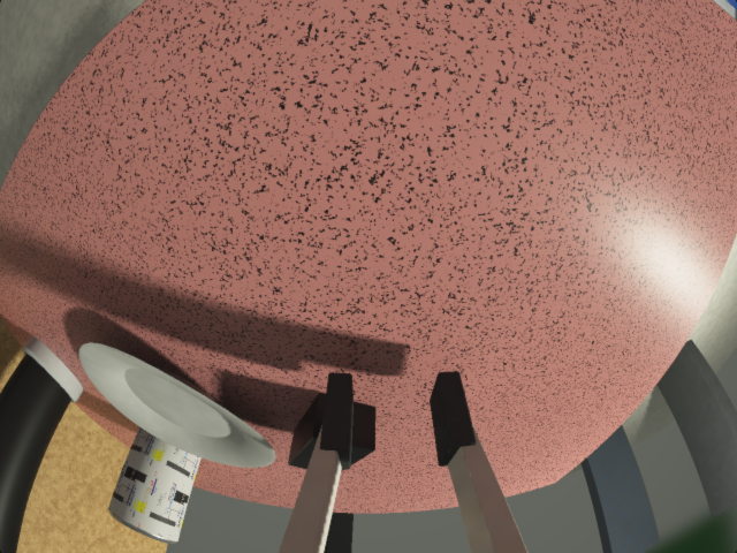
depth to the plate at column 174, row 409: 15.4 cm
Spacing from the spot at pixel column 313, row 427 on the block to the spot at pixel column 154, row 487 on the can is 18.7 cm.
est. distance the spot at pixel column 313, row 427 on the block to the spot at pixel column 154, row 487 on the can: 18.7 cm
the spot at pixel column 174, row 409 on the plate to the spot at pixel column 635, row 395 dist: 32.9 cm
